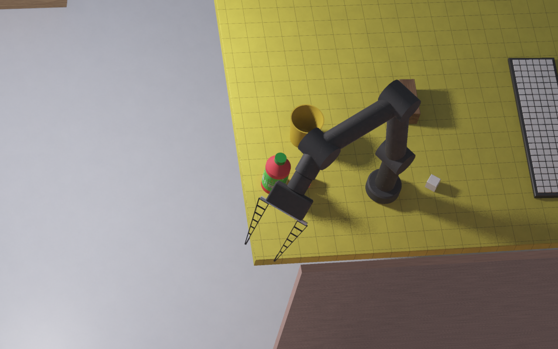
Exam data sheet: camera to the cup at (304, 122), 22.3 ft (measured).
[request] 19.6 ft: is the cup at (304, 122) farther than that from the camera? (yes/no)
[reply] yes
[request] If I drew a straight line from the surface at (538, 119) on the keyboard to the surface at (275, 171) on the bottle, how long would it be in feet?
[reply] about 3.4 ft
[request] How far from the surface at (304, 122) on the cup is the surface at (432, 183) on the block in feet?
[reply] about 1.6 ft
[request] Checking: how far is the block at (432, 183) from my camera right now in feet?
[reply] about 22.1 ft
